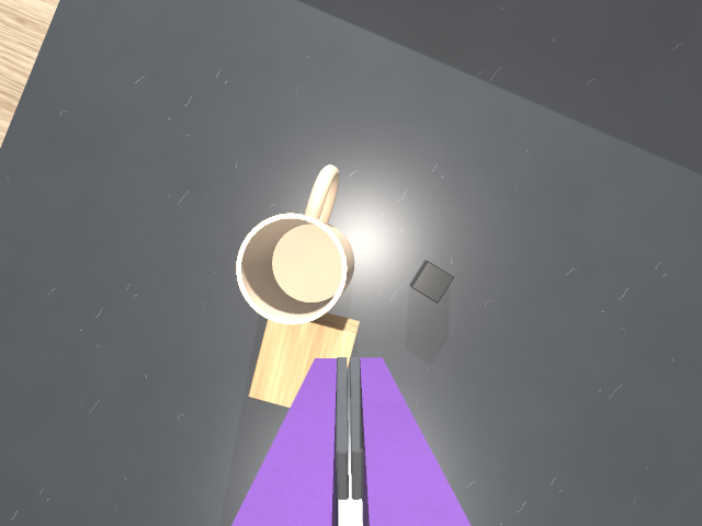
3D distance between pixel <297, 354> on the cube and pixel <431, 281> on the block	4.2 inches
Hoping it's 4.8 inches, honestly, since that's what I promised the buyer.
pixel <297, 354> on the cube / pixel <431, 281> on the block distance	4.2 inches
